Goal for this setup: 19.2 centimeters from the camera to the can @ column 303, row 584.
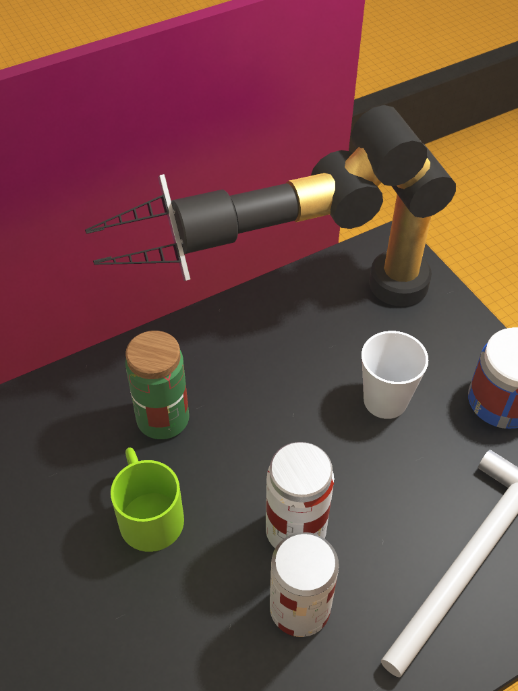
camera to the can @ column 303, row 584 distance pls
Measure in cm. 82.1
